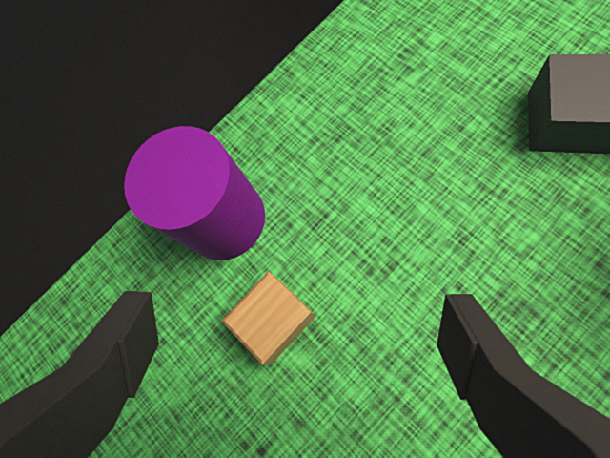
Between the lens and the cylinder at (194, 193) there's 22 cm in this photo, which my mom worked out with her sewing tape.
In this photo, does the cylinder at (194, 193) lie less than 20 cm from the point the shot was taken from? Nope.
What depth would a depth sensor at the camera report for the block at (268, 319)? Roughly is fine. 24 cm.
